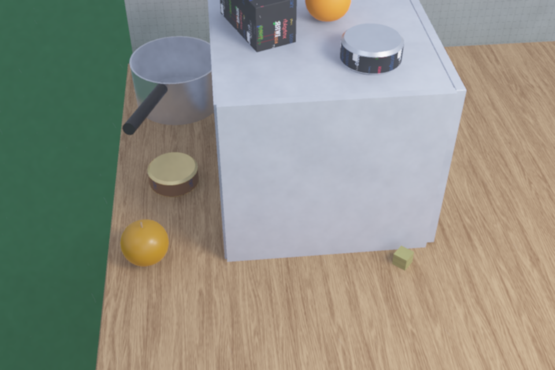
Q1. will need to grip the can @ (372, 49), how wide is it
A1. 0.082m

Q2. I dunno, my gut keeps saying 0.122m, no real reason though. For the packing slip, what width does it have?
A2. 0.082m

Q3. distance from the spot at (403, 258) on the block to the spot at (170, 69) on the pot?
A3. 0.66m

